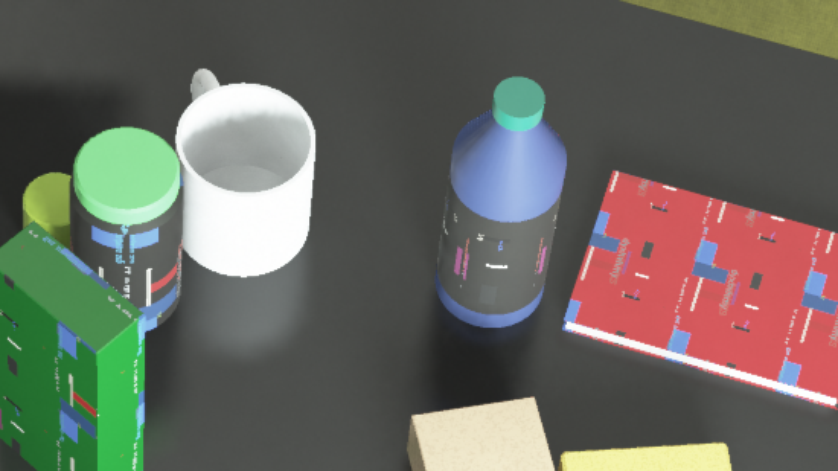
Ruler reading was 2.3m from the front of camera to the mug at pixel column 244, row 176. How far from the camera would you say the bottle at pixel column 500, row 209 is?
around 2.1m
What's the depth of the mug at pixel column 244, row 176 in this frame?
2.3m
